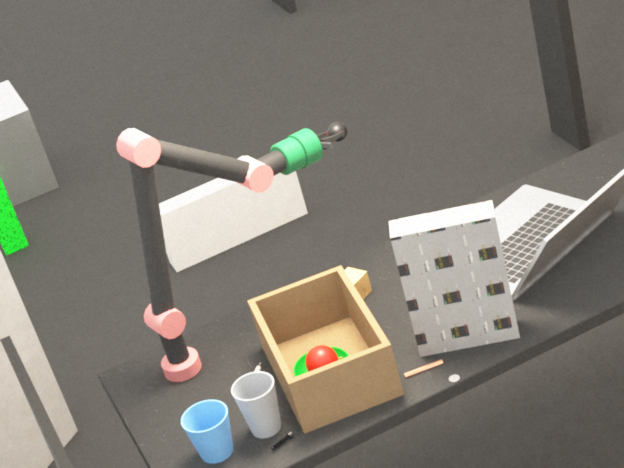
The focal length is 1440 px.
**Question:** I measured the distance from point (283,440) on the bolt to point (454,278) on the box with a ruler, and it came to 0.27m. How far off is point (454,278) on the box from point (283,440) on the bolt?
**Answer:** 0.27m

